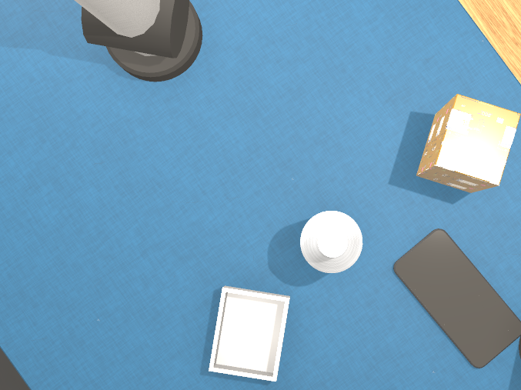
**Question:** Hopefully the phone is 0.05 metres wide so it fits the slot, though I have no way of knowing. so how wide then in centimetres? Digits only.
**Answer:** 7.5

